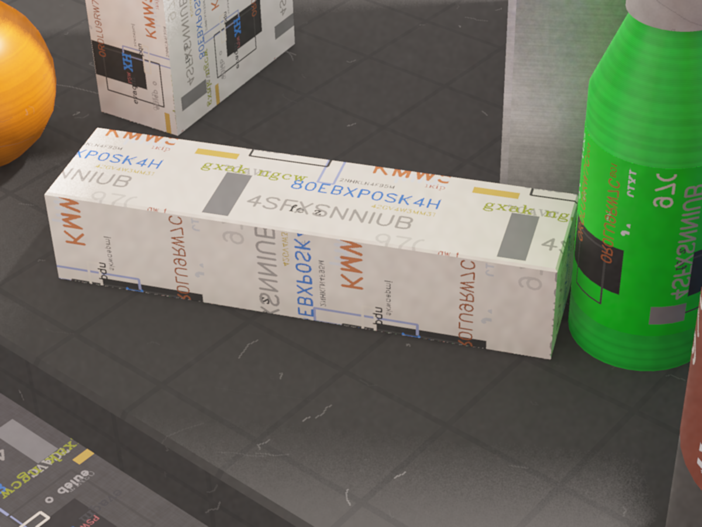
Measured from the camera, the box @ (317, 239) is 19.2 inches away.
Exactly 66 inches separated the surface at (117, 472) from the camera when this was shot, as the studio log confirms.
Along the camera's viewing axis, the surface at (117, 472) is 66 inches out.
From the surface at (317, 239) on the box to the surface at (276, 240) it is 0.6 inches.
